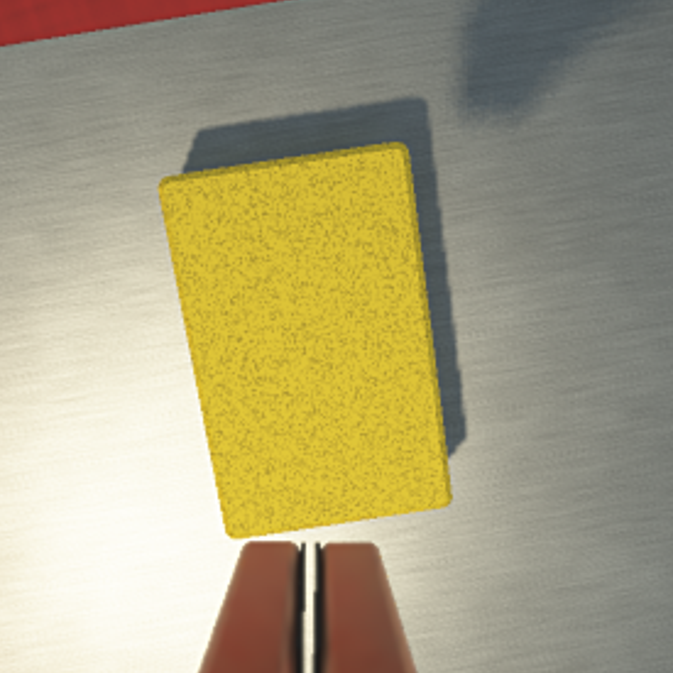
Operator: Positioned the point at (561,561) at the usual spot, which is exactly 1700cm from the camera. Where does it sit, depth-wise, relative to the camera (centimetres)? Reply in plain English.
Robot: I think there's been a mix-up: it looks like 30.5cm, not 1700cm.
